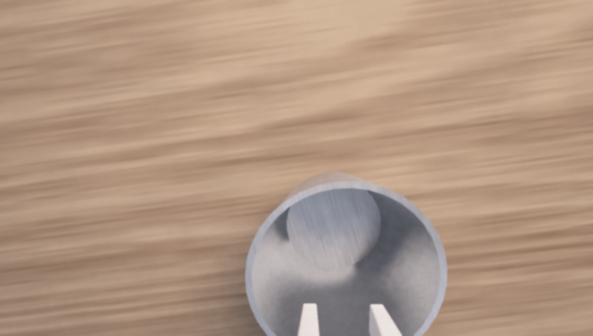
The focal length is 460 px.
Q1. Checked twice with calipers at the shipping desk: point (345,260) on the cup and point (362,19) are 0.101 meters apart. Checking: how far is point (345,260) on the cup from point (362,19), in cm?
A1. 10.1

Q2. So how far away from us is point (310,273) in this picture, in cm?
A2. 19.3

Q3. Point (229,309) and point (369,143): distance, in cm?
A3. 9.8

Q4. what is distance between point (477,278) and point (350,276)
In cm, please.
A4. 5.9

